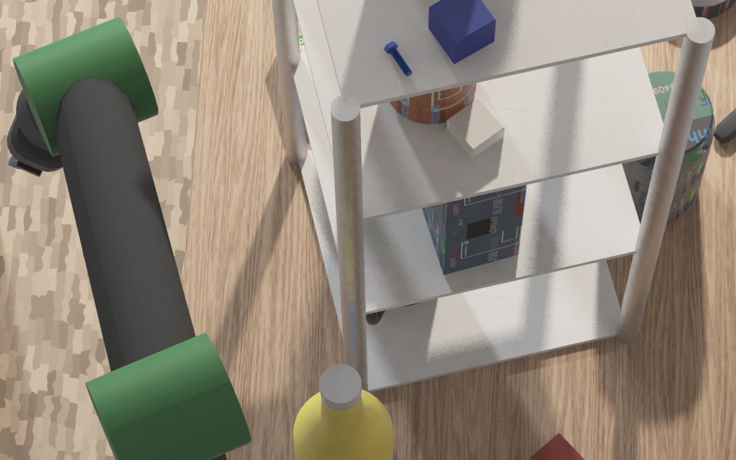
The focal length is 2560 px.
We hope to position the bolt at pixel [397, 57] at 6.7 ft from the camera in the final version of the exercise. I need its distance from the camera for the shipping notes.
5.3 ft.
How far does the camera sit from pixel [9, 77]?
10.3 ft.
